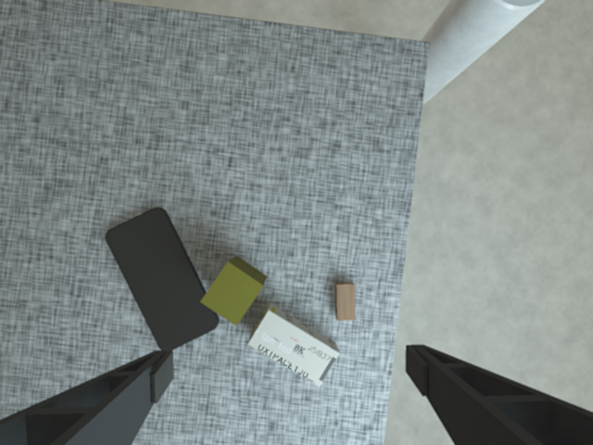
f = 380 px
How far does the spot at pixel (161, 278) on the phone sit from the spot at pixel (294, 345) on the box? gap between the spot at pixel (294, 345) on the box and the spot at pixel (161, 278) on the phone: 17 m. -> About 17.1 centimeters, going by the photo. Is 17 m a typo?
